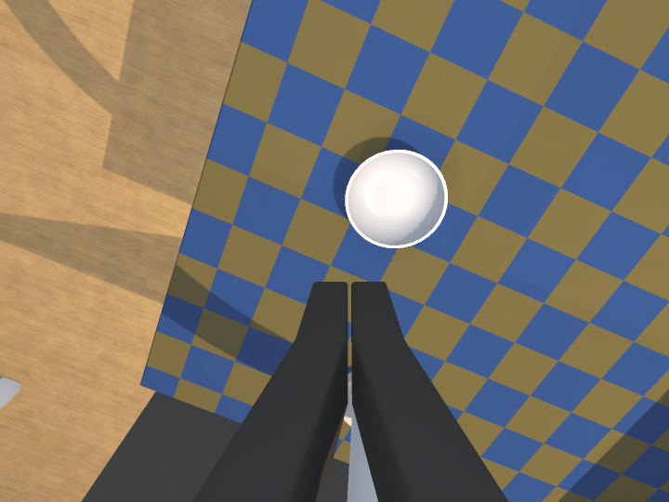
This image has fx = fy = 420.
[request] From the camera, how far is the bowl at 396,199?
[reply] About 41.1 cm
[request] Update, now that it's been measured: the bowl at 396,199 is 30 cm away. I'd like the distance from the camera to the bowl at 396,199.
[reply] 30 cm
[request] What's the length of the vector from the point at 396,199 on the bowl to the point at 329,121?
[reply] About 7.2 cm
